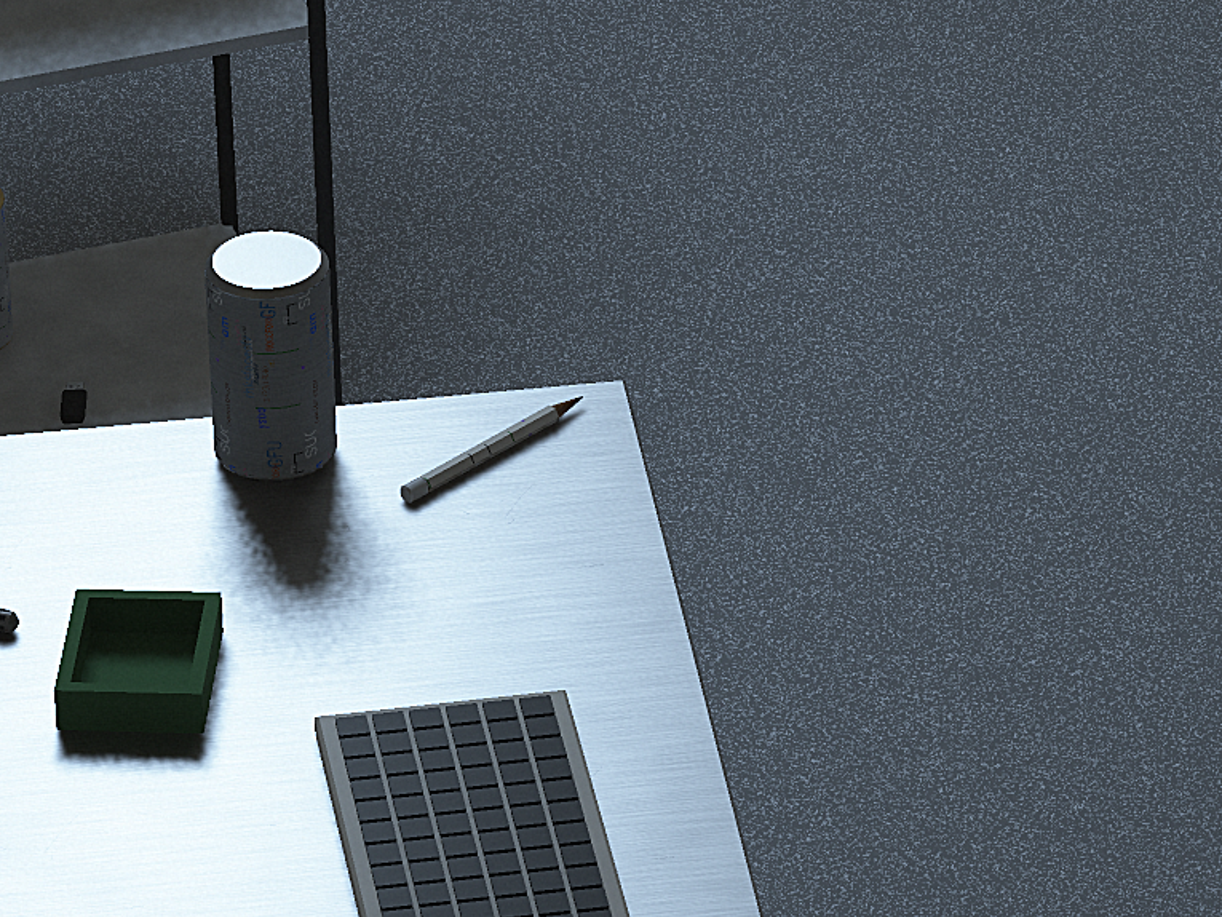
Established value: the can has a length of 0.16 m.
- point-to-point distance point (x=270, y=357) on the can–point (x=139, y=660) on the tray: 0.24 m
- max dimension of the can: 0.16 m
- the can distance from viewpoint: 5.48 m
